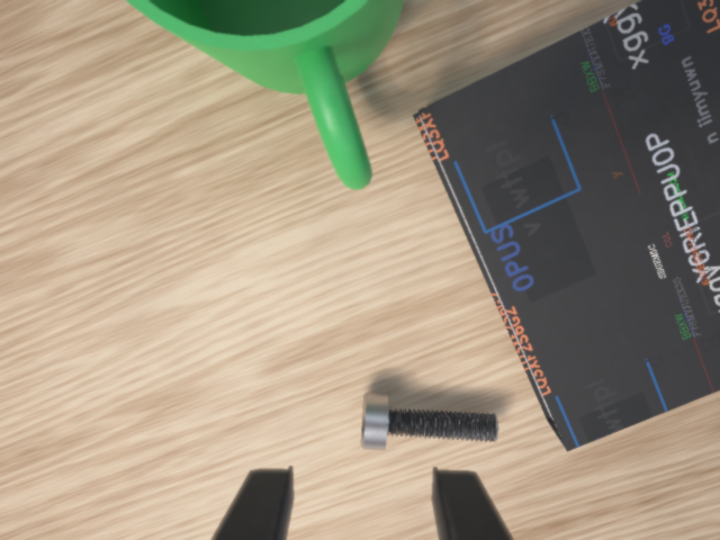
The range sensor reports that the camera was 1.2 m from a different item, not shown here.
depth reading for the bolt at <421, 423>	0.22 m.
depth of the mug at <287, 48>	0.12 m.
